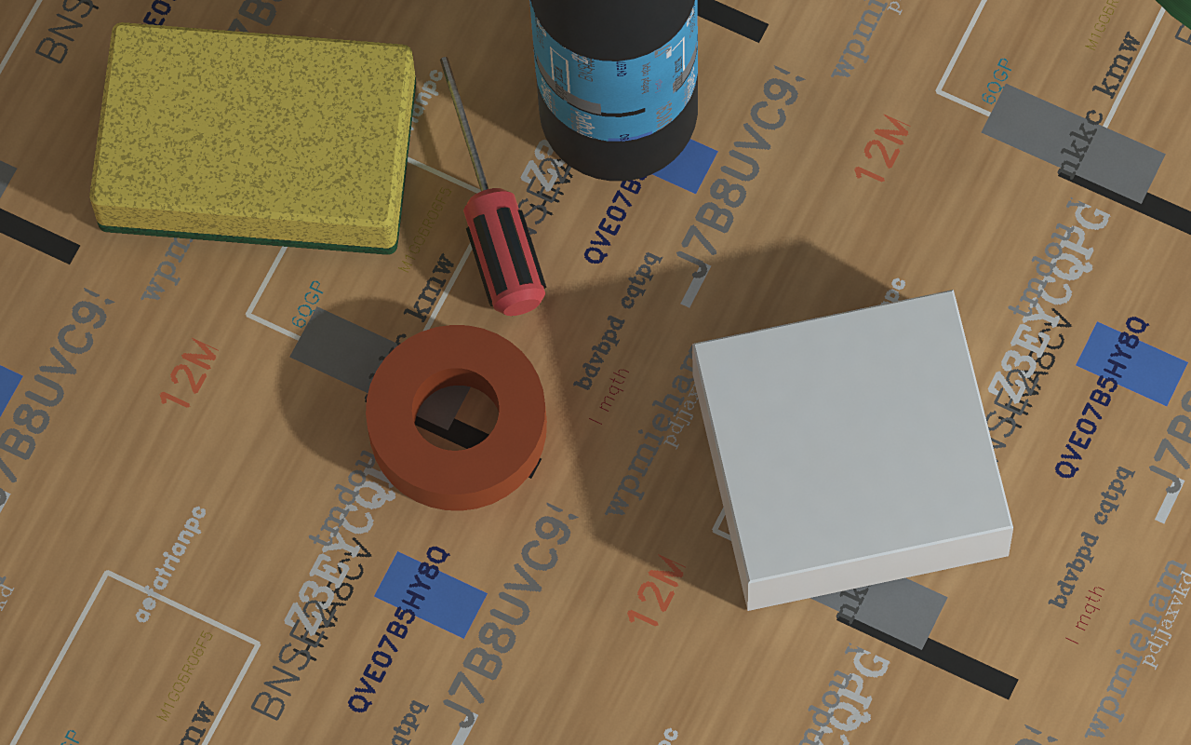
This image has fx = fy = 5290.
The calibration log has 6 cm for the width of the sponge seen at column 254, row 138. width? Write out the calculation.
Physical size: about 6.0 cm (given)
Answer: 6.0 cm
